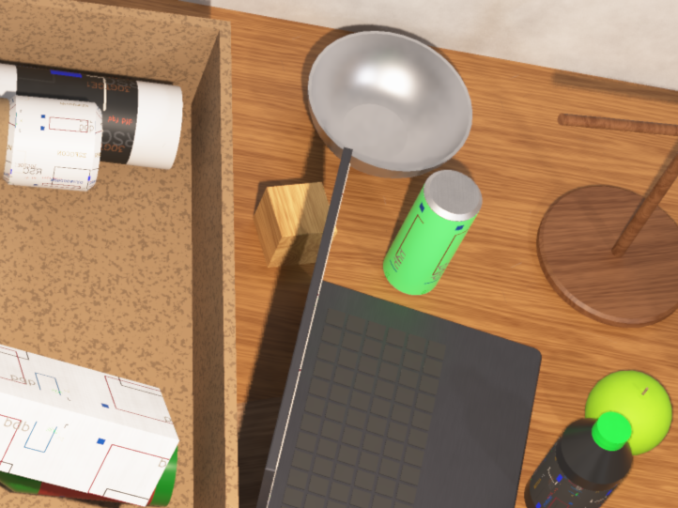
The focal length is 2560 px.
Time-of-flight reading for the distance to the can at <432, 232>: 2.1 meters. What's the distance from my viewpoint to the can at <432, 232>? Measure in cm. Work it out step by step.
Depth ≈ 210.0 cm (given)
No estimate is needed, so the answer is 210.0 cm.
